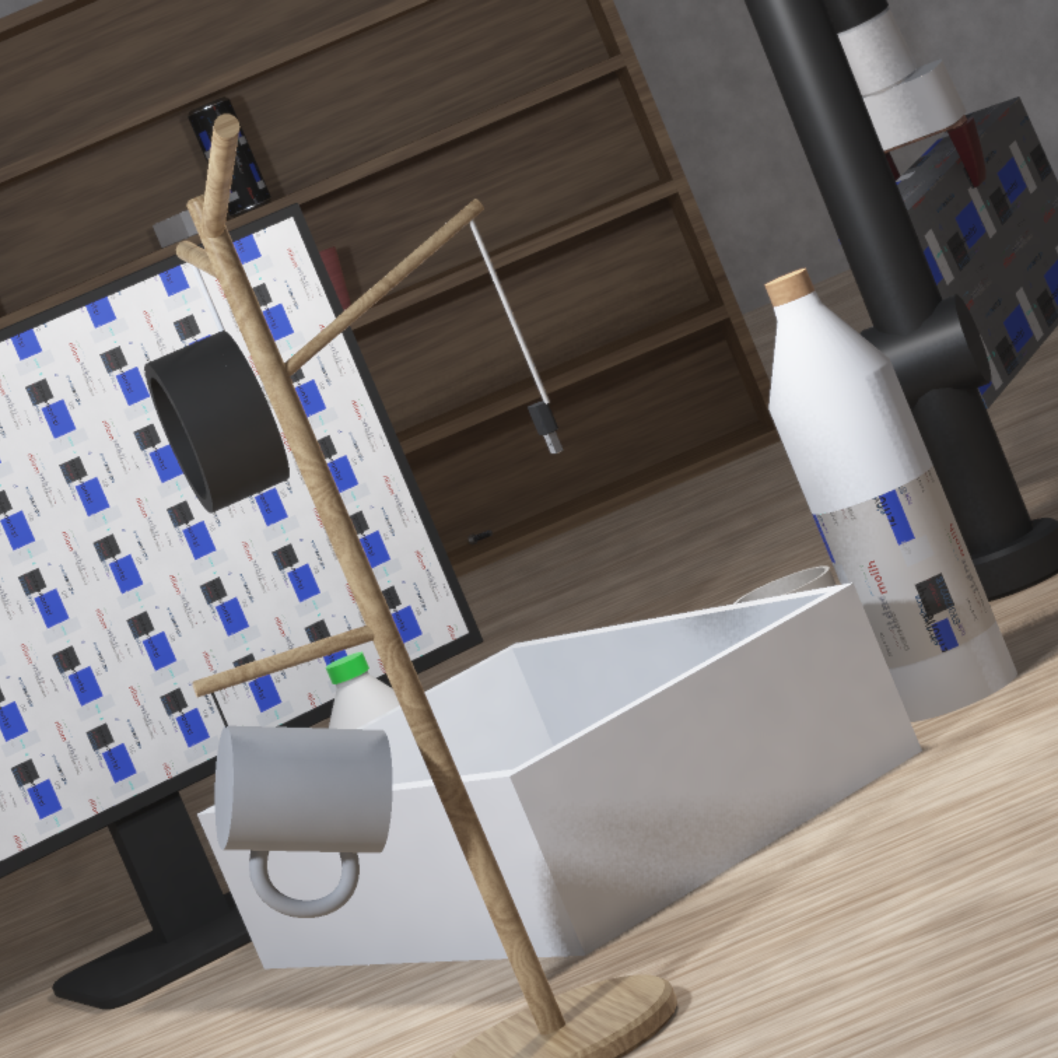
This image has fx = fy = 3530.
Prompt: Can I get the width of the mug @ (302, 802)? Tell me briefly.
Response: About 0.3 feet across.

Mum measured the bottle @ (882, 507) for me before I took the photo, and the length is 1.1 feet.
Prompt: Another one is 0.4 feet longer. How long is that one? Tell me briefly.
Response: Going by the figure you gave, it's 1.5 feet.

